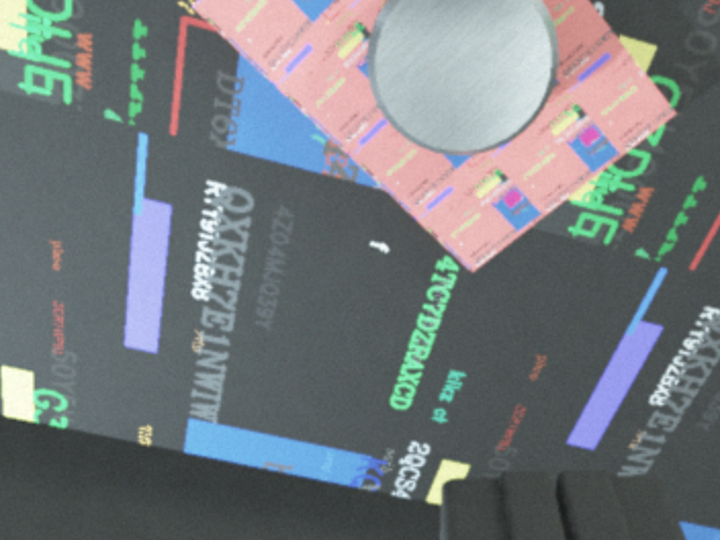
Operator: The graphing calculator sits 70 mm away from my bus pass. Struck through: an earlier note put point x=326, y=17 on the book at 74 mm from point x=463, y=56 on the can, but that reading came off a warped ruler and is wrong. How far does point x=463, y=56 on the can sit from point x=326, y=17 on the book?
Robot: Roughly 73 mm.
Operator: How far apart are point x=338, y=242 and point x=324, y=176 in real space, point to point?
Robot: Roughly 42 mm.
